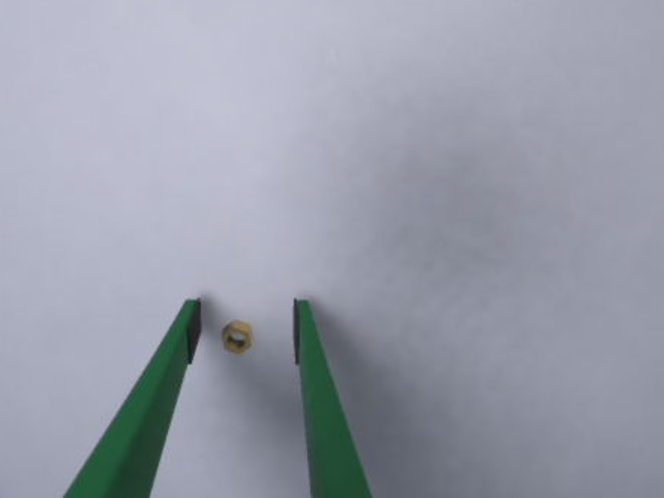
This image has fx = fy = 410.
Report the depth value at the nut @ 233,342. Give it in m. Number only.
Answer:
0.193
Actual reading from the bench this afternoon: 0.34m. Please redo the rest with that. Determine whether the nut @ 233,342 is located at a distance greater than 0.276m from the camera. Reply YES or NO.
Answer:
YES
